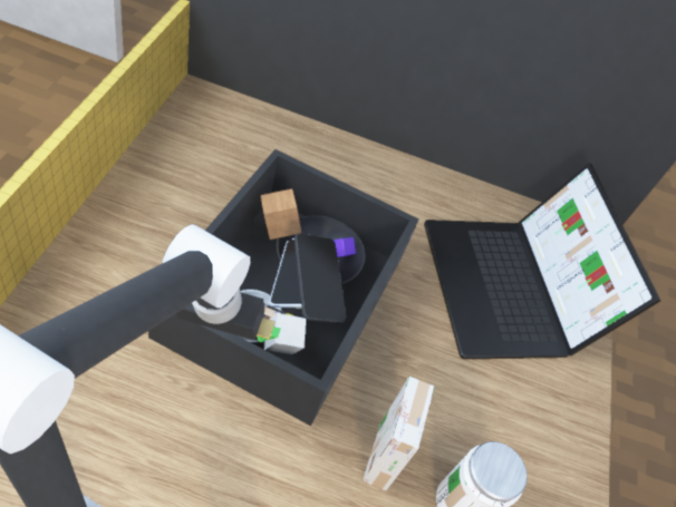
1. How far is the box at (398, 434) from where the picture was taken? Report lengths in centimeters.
87.6cm.
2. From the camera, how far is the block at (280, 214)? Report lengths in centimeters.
115.6cm.
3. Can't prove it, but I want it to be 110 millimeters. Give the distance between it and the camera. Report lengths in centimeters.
115.6cm.
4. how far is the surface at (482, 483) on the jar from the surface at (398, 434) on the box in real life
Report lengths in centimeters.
13cm.
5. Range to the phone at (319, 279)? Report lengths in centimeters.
108.3cm.
